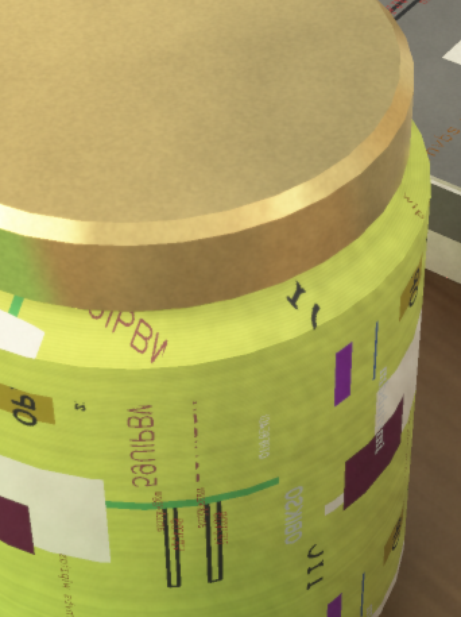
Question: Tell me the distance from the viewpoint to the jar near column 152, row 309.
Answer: 220 mm.

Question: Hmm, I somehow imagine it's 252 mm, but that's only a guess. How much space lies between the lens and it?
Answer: 220 mm.

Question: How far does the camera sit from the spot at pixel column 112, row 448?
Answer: 233 mm.

